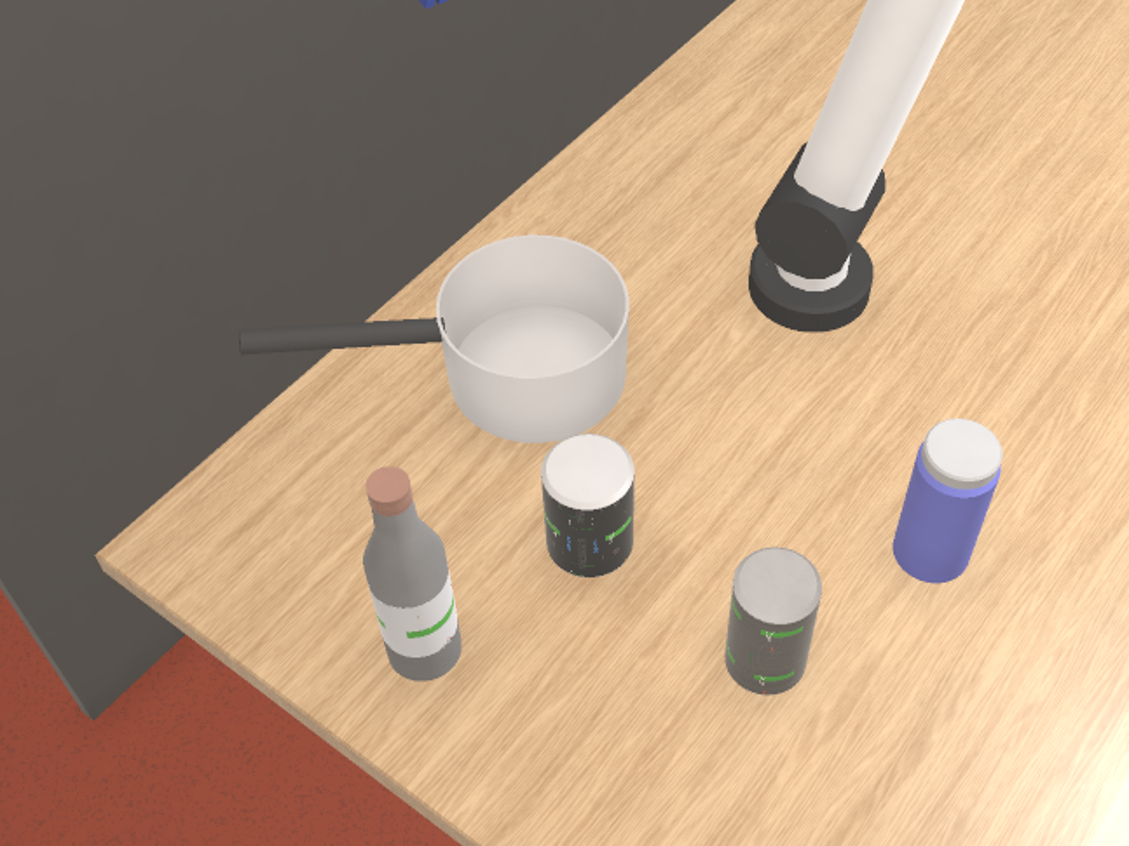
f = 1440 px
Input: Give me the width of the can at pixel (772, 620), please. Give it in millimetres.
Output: 62mm
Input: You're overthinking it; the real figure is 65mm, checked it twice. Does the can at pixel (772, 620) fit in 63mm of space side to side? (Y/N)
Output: N
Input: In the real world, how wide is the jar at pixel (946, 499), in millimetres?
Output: 65mm
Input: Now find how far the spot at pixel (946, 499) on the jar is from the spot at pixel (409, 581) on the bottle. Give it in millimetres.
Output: 434mm
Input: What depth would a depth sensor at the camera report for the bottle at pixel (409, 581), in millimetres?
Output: 1086mm
